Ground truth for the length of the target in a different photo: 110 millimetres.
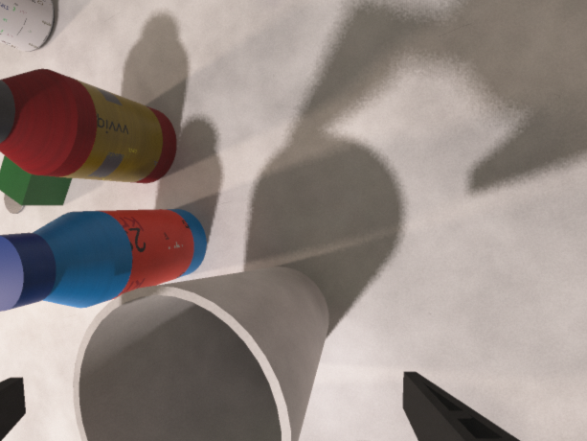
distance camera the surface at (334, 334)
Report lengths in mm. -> 208 millimetres
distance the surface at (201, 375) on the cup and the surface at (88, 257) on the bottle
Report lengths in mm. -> 82 millimetres
